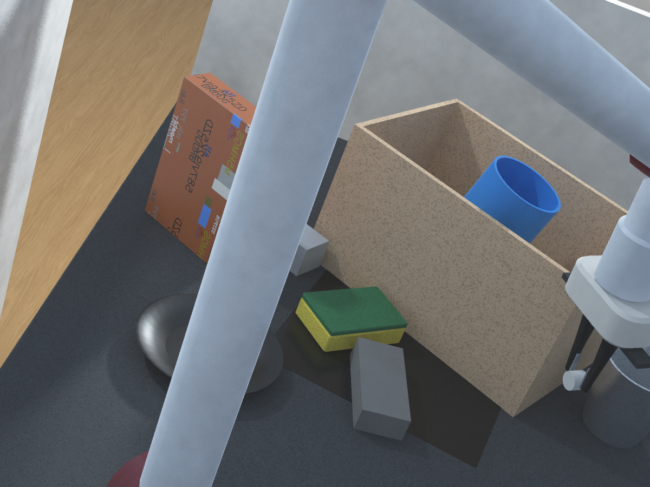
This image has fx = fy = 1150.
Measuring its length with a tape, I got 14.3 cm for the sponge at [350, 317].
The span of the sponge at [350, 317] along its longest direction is 14.3 cm.
